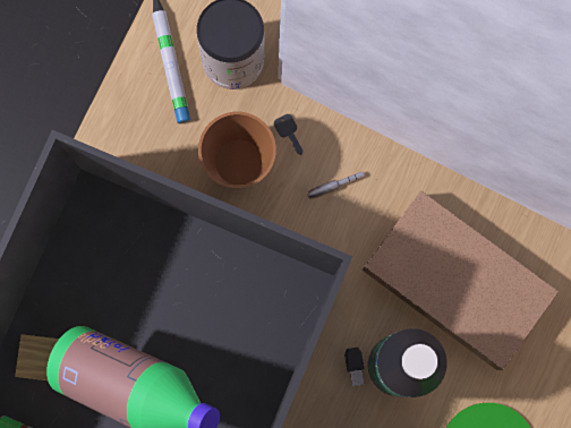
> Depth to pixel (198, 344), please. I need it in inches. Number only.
53
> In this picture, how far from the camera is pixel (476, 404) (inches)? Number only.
52.8
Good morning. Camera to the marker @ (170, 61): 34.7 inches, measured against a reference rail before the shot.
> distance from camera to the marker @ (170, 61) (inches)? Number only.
34.7
